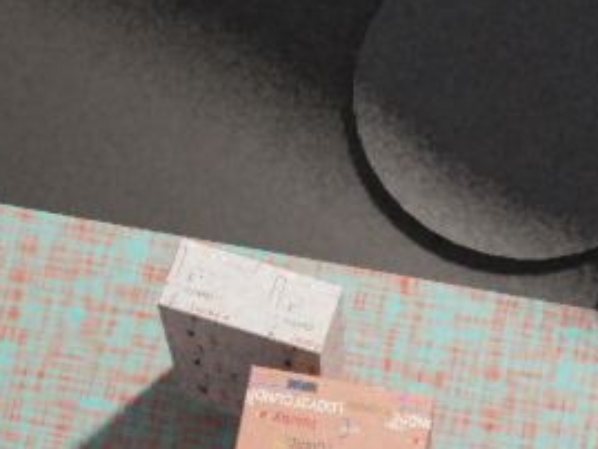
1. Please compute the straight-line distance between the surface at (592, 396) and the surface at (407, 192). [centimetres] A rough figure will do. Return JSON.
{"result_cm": 15}
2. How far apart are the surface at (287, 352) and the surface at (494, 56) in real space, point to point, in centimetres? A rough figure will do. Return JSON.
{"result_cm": 29}
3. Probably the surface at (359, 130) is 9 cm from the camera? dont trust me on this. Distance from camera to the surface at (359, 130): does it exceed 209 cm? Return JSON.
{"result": false}
